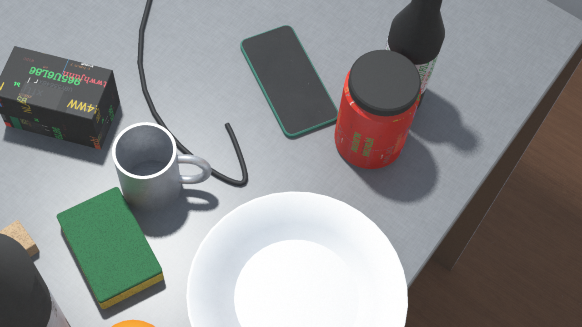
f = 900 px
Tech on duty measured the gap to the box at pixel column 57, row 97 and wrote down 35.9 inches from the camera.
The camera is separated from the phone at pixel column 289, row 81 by 39.5 inches.
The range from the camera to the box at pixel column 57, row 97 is 35.9 inches.
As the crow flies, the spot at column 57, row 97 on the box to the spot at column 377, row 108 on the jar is 12.7 inches.
